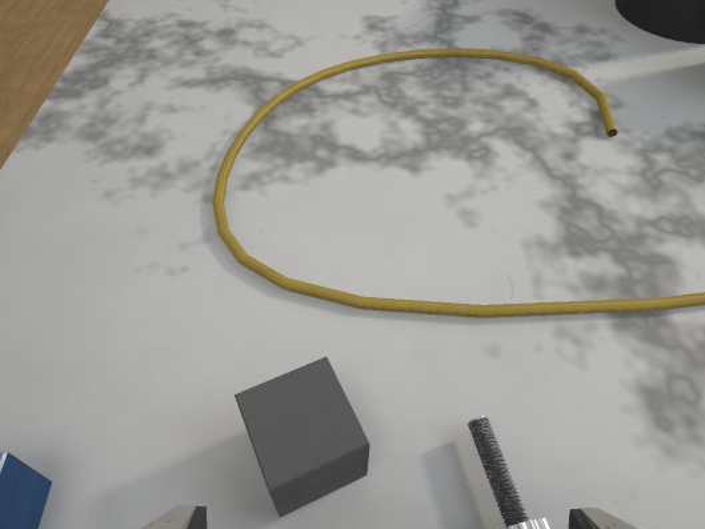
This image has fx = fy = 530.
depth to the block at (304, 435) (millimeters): 164
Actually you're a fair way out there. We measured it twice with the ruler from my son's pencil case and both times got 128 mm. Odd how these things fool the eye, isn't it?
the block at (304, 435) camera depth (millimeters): 128
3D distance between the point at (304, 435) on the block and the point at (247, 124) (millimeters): 150
